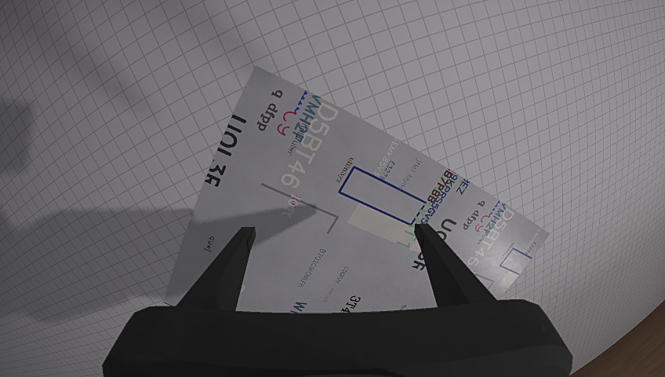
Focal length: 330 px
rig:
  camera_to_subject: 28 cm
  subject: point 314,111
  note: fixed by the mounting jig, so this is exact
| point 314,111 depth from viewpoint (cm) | 28 |
